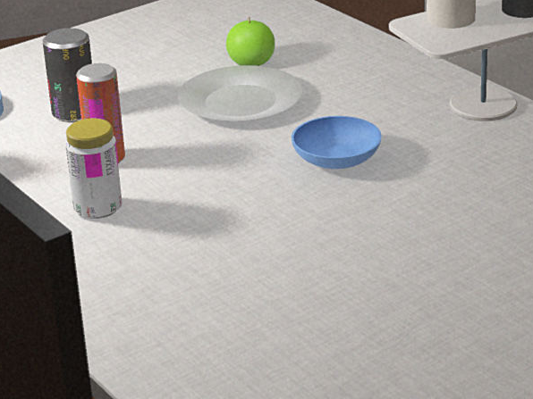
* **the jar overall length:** 0.13 m
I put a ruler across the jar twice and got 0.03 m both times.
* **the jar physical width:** 0.03 m
